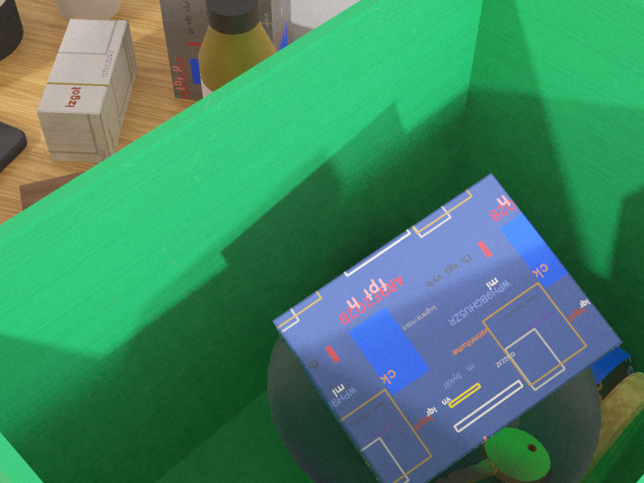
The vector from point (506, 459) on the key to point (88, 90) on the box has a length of 37.2 cm.
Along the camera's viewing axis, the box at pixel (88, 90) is 60 cm out.
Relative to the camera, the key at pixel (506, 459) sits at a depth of 36.6 cm.
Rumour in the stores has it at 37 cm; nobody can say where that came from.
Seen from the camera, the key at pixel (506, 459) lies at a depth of 36.6 cm.
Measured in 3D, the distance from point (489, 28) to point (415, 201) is 10.8 cm.
